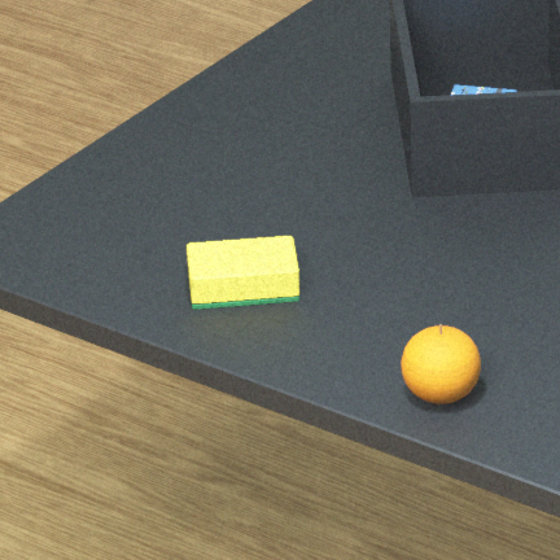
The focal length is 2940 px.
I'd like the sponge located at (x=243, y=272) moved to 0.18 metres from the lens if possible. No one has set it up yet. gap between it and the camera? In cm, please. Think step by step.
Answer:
Physical size ≈ 11.2 cm
Opposite edges: (188, 276), (297, 268)
Size in the image = sqrt((297 - 188)^2 + (276 - 268)^2) = 109 px
Distance from the camera = focal length * physical size / size in the image = 2940 * 11.2 / 109 = 302.1 cm
